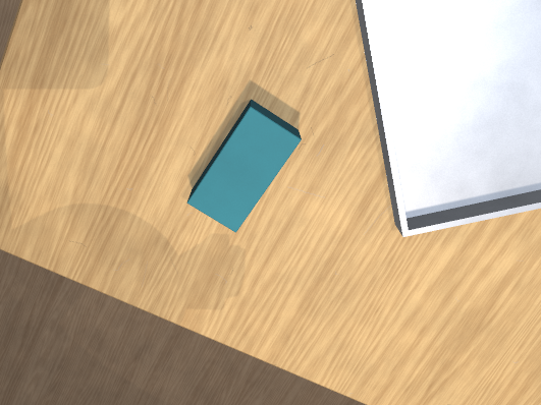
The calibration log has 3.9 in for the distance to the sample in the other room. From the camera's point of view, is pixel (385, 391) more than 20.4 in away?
No
